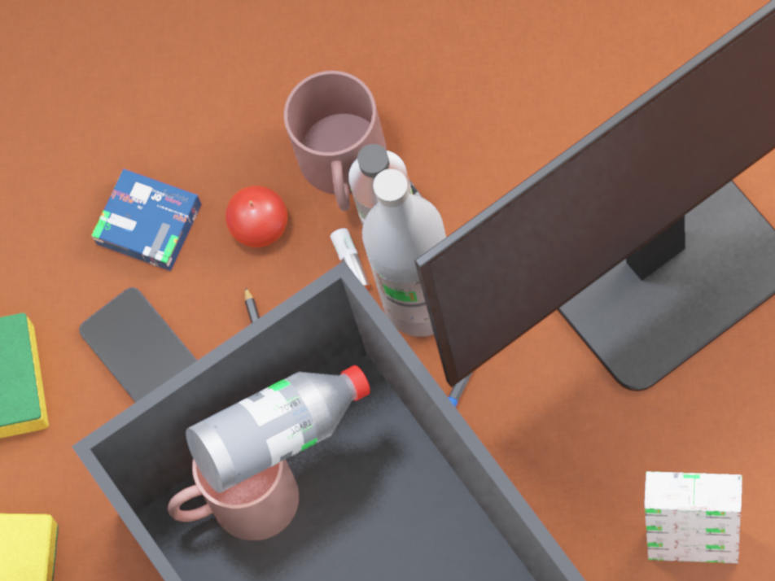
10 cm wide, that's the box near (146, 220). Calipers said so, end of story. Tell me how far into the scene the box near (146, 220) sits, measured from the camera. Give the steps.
Physical size = 10.0 cm, as given
Opposite edges: (106, 205), (187, 234)
Size in pixels = sqrt((187 - 106)^2 + (234 - 205)^2) = 86 px
Focal length: about 2890 px
Depth = focal length * physical size / size in pixels = 2890 * 10.0 / 86 = 336.0 cm
